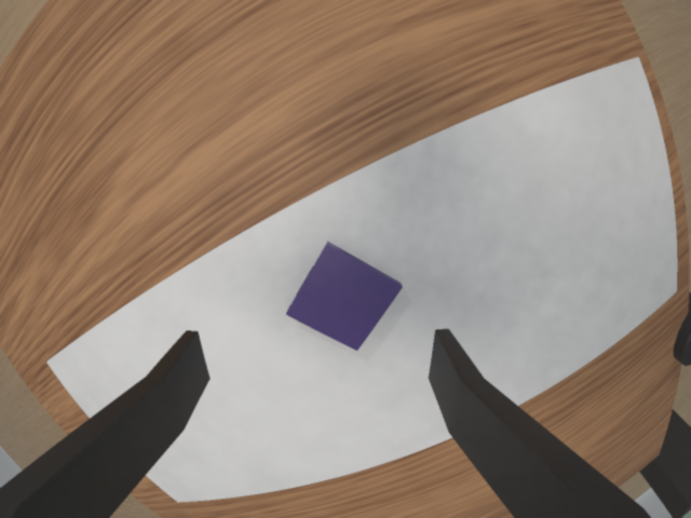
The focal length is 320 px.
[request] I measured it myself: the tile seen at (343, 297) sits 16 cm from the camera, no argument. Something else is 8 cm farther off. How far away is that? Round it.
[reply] Going by the figure you gave, it's 24 cm.
